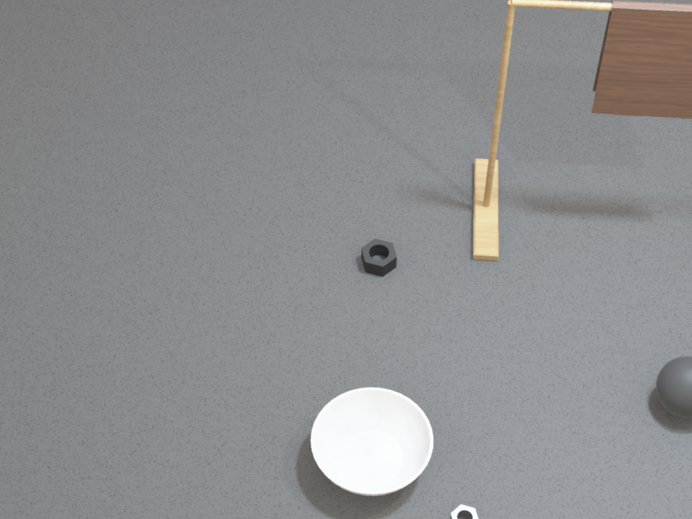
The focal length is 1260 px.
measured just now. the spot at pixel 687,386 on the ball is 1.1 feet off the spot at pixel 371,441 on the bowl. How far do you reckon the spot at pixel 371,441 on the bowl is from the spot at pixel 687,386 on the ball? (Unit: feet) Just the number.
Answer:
1.1
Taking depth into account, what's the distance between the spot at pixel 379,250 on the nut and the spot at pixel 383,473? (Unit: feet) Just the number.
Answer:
1
